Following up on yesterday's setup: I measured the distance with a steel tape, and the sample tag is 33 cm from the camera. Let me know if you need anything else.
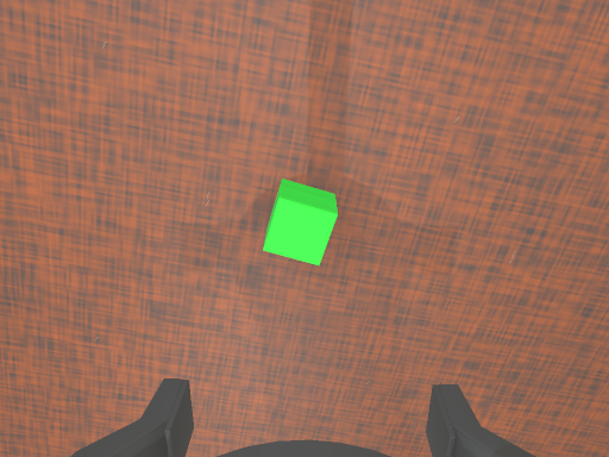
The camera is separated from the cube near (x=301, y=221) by 31 cm.
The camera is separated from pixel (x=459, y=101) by 31 cm.
